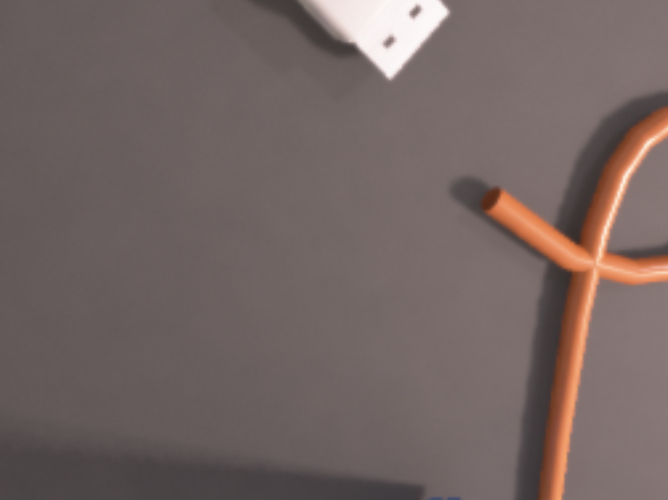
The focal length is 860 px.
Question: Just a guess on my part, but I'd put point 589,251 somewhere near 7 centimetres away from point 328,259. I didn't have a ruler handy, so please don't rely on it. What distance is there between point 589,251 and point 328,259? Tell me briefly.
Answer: roughly 5 centimetres

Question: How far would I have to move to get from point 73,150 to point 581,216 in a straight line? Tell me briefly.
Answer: About 9 centimetres apart.

